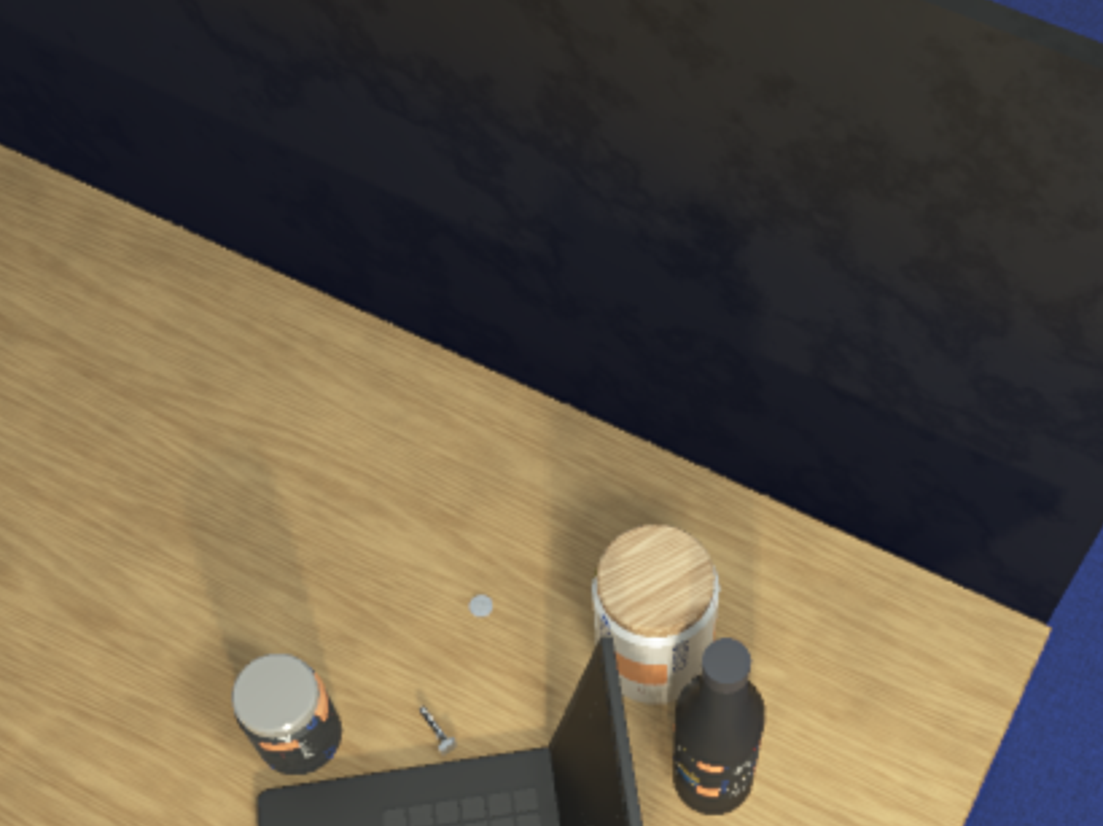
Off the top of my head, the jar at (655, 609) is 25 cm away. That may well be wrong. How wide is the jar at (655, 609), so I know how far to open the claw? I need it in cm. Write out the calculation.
Depth ~ 109.7 cm
Endpoints: (595, 614), (714, 614)
Size in pixels = 714 - 595 = 119 px
Focal length ~ 1590 px
Actual size = depth * size in pixels / focal length = 109.7 * 119 / 1590 = 8.2 cm
